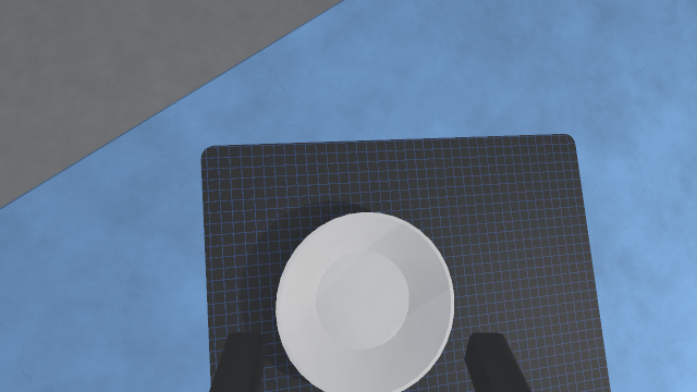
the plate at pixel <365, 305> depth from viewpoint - 30.5 centimeters.
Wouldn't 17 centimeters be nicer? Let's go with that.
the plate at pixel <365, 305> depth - 30.5 centimeters.
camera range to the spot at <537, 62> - 36.8 centimeters.
